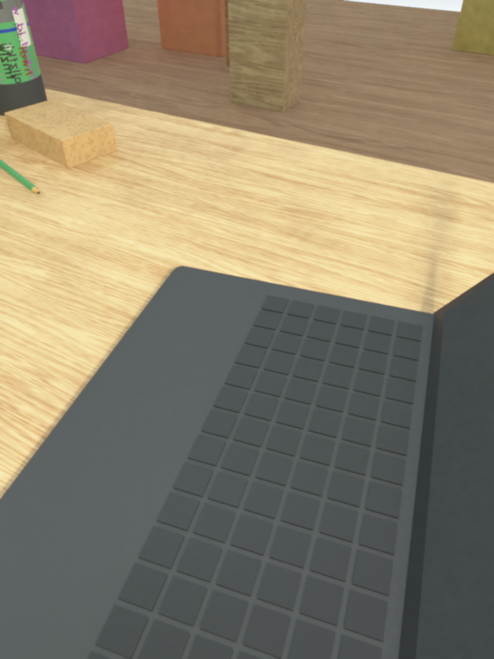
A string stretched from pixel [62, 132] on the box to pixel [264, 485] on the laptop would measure 0.47 m.
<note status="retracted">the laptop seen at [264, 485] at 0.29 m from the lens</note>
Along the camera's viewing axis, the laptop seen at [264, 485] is 0.27 m out.
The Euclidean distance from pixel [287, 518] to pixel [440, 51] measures 3.62 m.
